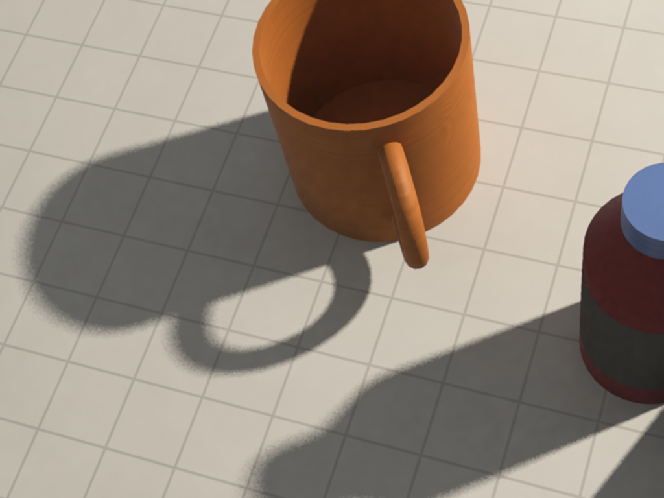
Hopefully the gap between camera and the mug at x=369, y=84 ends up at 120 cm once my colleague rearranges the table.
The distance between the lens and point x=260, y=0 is 63.8 cm.
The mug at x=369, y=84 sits 59.9 cm from the camera.
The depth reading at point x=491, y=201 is 56.4 cm.
